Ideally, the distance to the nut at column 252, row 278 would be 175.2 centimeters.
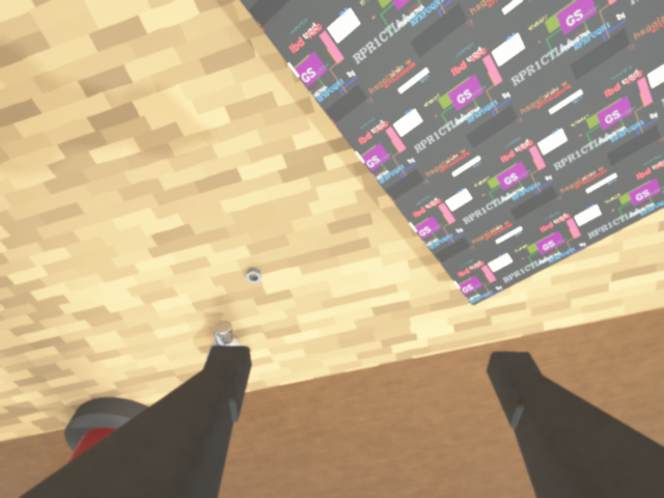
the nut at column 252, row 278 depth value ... 28.3 centimeters.
